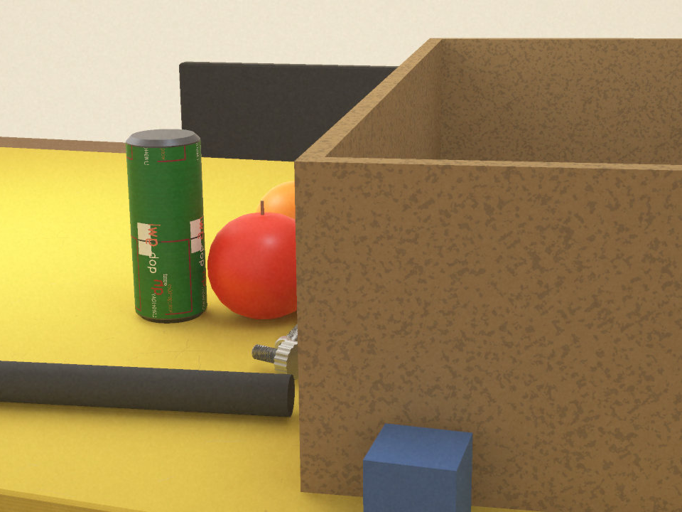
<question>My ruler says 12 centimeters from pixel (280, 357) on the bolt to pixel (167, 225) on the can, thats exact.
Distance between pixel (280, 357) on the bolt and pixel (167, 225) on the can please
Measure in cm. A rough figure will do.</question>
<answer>12</answer>
